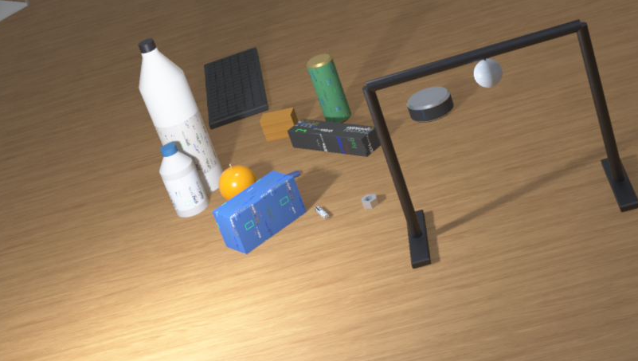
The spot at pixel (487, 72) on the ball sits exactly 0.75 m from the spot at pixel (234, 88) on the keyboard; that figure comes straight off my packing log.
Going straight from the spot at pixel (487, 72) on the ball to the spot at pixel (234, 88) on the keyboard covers 0.75 m.
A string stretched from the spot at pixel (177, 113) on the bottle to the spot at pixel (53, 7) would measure 1.2 m.
